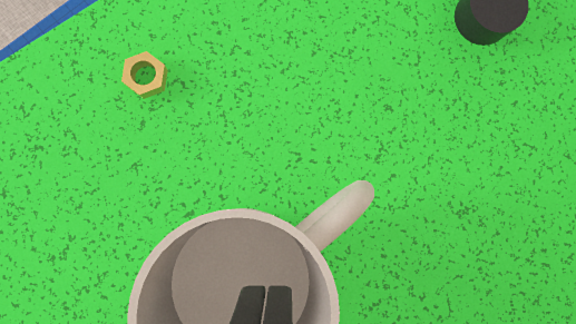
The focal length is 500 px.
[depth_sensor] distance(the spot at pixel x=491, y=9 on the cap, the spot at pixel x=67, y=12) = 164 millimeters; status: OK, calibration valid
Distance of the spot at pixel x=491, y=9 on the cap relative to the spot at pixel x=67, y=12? The stated value is 164 millimeters.
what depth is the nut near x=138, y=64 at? It's 187 millimeters away.
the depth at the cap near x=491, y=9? The depth is 188 millimeters.
